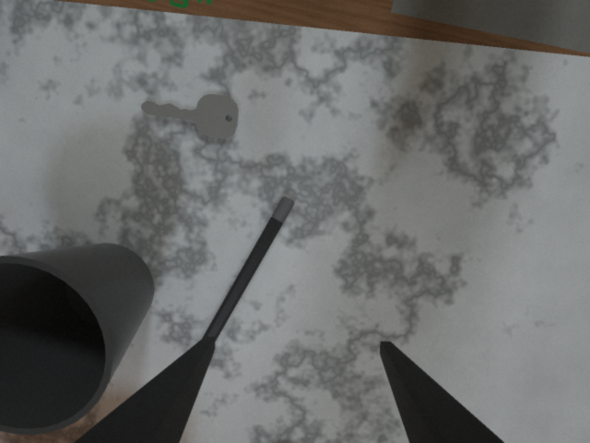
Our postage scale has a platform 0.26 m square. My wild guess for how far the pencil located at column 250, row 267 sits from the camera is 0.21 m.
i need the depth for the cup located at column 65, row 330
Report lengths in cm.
about 22.6 centimetres

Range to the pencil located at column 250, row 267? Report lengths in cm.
about 23.1 centimetres

